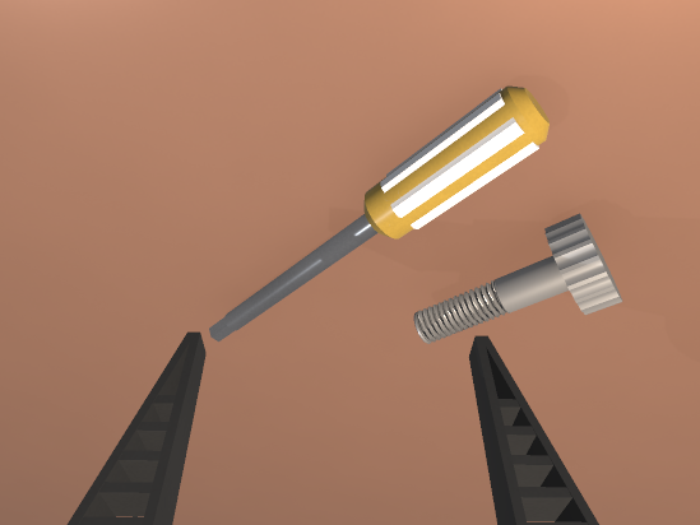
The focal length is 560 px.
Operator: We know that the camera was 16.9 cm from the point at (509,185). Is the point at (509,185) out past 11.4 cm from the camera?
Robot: Yep
